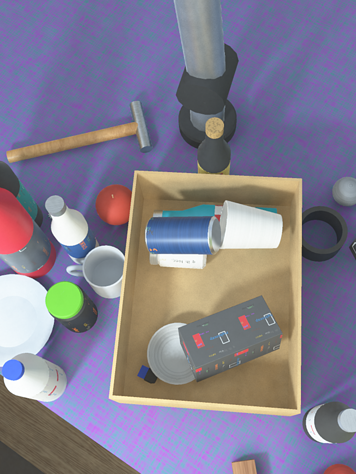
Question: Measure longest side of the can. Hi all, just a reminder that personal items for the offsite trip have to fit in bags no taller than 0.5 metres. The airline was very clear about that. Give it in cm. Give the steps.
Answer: Distance from the camera ≈ 98.8 cm
Edge pixels: (144, 235), (220, 235)
Apparent span = 220 − 144 = 76 px
Focal length ≈ 570 px
Actual span = distance from the camera × apparent span ÷ focal length = 98.8 × 76 ÷ 570 = 13.2 cm
